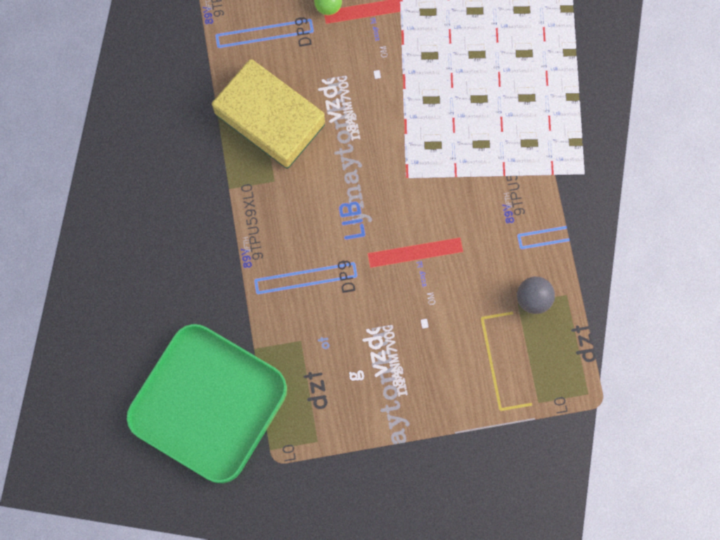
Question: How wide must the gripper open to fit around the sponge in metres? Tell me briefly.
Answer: Maybe 0.08 metres.

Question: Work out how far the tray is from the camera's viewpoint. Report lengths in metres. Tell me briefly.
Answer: Approximately 1.41 metres.

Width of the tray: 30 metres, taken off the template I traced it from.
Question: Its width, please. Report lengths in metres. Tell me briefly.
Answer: That 30 metres doesn't fit this picture. I'd estimate 0.14 metres.

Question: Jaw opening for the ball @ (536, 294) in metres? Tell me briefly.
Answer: Close to 0.04 metres.

